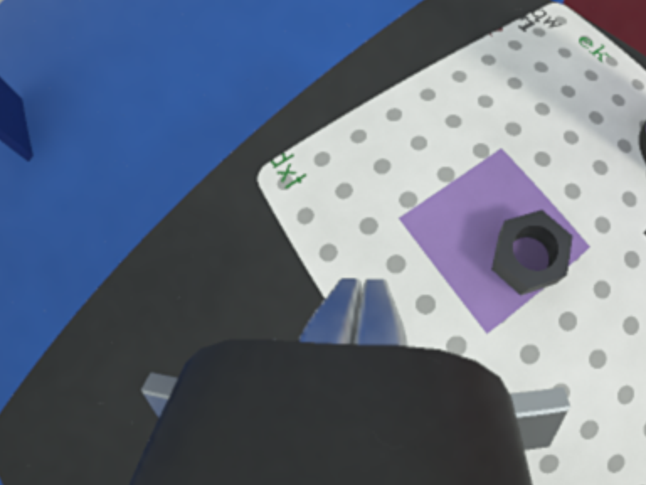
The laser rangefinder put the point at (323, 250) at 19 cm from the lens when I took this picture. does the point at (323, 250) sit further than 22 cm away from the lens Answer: No
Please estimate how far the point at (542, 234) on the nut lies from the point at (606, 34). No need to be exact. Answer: About 16 cm
